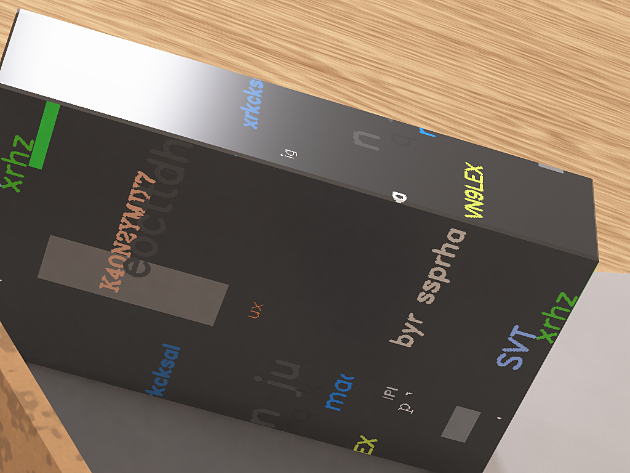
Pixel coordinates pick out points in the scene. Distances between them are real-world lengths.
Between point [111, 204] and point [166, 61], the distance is 4.4 centimeters.
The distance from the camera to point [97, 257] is 55.8 centimeters.
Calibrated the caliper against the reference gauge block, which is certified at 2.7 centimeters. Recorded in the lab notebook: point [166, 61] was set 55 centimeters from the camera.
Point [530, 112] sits 215 centimeters from the camera.
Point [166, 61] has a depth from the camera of 55 centimeters.
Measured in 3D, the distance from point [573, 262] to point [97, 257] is 13.5 centimeters.
